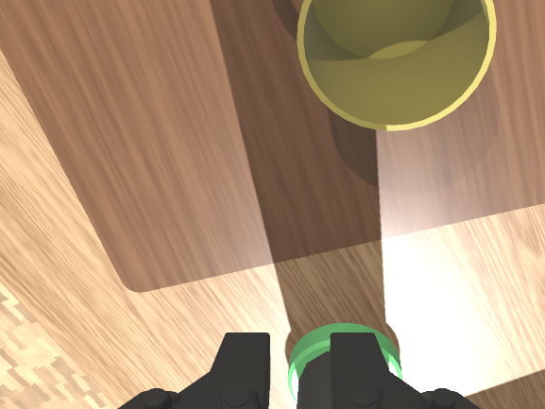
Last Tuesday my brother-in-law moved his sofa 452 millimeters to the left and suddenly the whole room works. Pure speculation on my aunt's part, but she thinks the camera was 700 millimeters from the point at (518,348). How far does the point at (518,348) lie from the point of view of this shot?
527 millimeters

